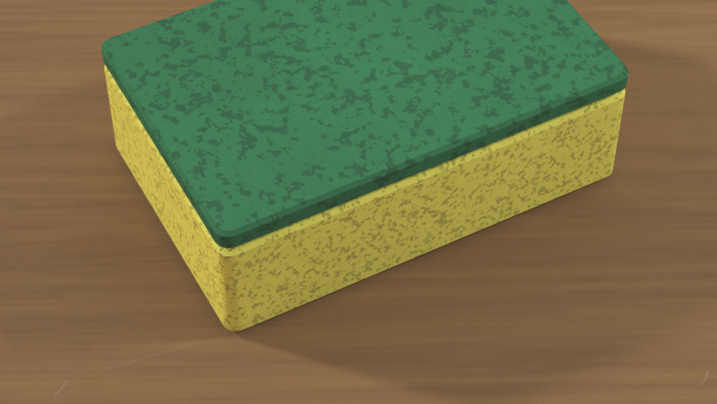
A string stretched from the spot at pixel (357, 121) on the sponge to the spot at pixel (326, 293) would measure 1.7 in.
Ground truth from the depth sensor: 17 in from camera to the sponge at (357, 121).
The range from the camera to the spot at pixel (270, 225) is 16.3 in.
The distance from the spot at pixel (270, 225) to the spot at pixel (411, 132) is 1.7 in.
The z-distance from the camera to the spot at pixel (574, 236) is 18.1 in.
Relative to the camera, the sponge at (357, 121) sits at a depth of 17 in.
